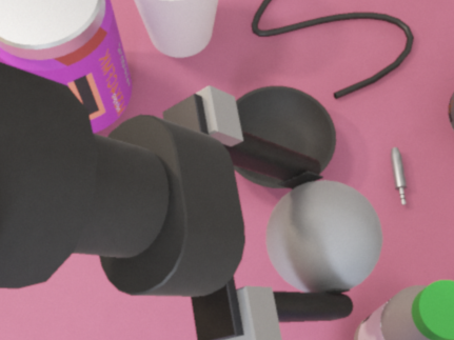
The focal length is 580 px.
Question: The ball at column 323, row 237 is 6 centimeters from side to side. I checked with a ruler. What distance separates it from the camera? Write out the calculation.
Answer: Real size ~ 6.0 cm, as given
Edges: (267, 241), (381, 230)
Size in pixels = sqrt((381 - 267)**2 + (241 - 230)**2) = 115 px
Distance from the camera = focal length * real size / size in pixels = 580 * 6.0 / 115 = 30.3 cm
